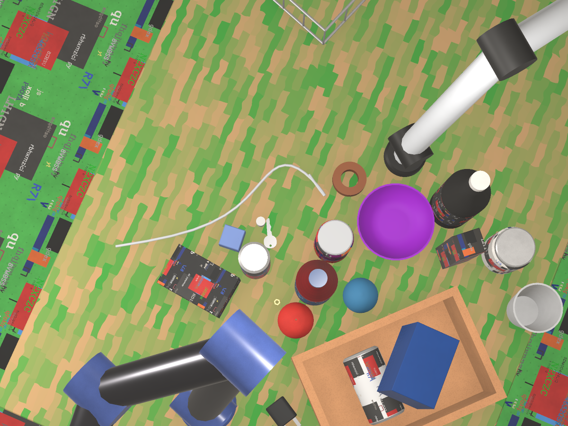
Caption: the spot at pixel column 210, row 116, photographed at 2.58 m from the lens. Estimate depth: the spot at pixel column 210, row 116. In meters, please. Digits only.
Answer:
2.58
